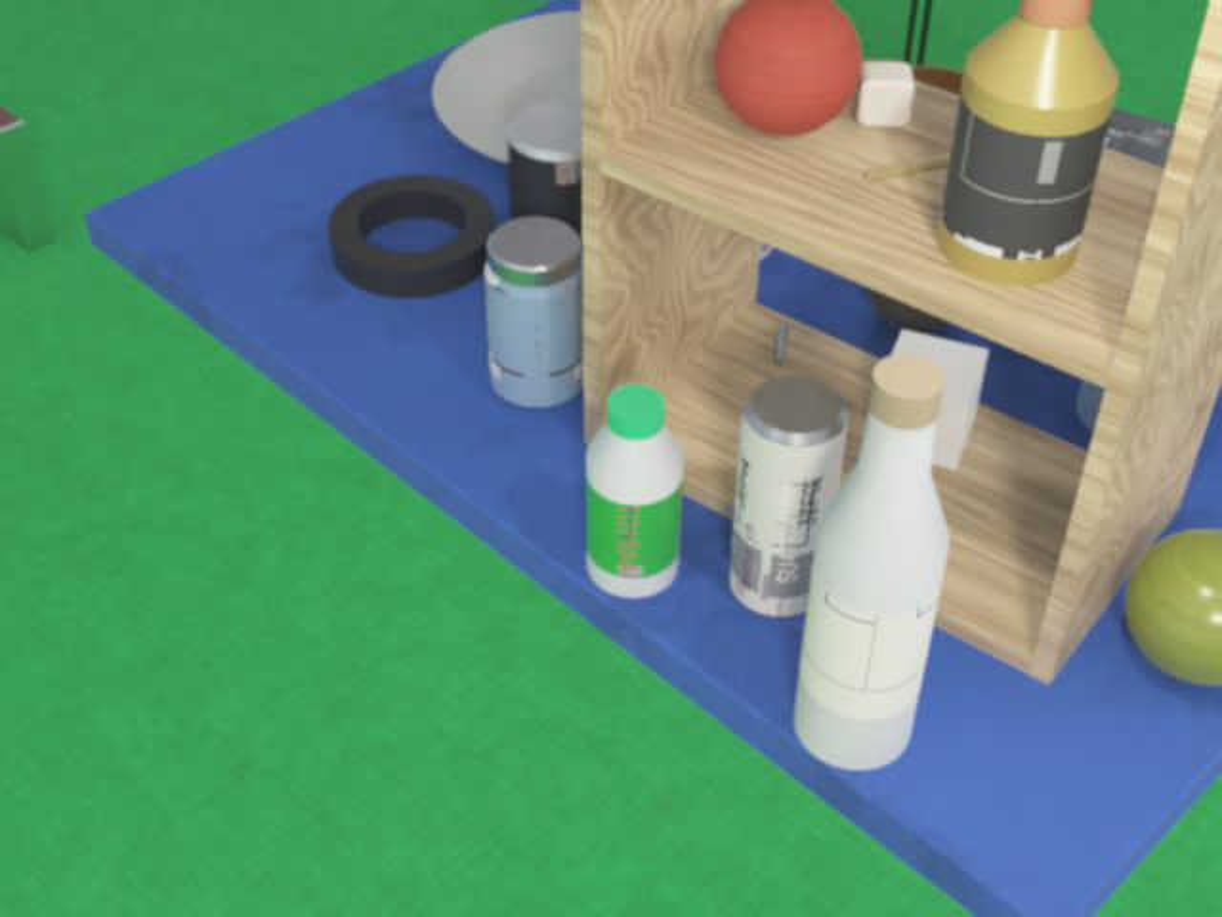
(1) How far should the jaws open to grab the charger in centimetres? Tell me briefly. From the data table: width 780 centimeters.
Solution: 780 centimeters can't be right. It looks like about 2.8 centimeters.
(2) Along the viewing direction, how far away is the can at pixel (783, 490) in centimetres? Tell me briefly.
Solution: 83.8 centimeters.
